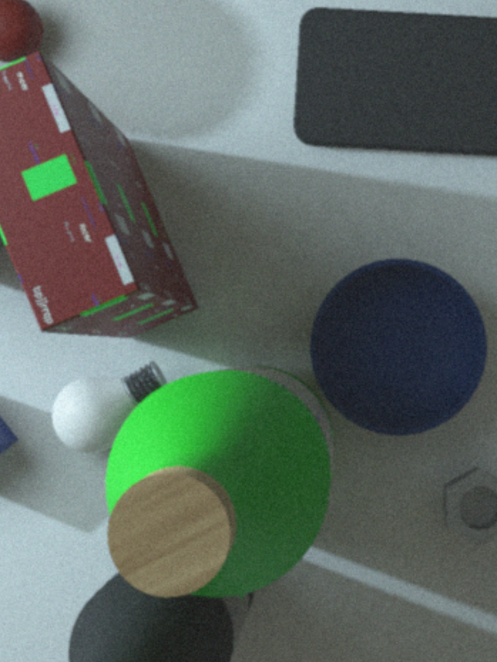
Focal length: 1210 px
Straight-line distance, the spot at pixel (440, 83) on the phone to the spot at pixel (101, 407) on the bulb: 22.7 cm.
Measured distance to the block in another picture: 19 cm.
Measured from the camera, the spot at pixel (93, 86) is 60.9 cm away.
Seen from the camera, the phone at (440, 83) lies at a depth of 58.7 cm.
